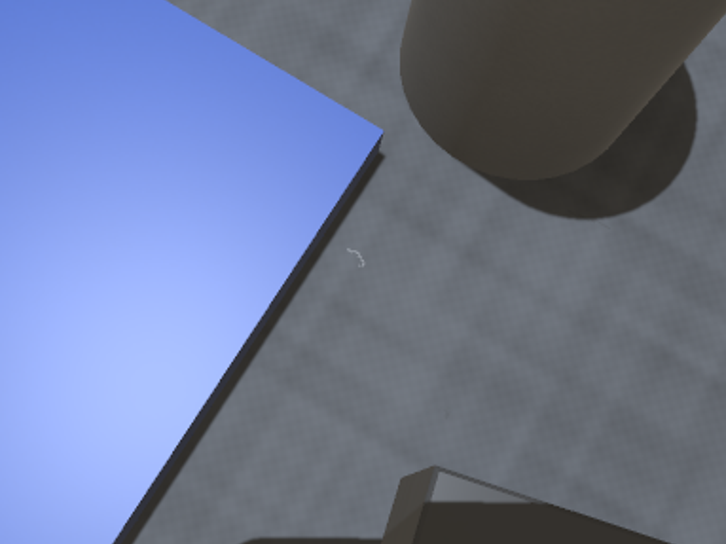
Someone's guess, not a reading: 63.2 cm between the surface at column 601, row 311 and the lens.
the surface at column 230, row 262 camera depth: 13 cm
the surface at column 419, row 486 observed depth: 10.9 cm
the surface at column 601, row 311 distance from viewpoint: 14.1 cm
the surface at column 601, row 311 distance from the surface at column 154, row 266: 6.6 cm
